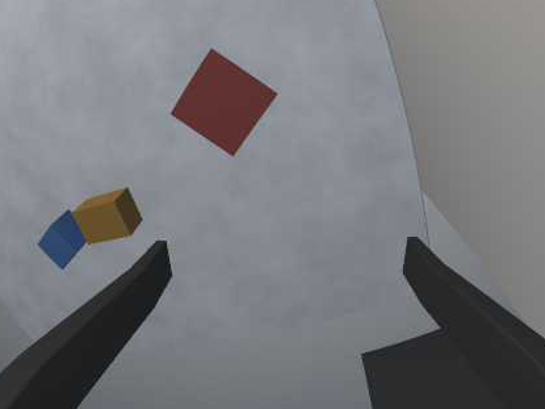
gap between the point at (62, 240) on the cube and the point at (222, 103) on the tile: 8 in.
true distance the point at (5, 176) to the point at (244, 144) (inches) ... 11
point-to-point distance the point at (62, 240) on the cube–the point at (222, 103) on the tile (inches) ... 8
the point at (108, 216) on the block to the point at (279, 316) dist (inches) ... 8
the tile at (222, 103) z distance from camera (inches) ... 10
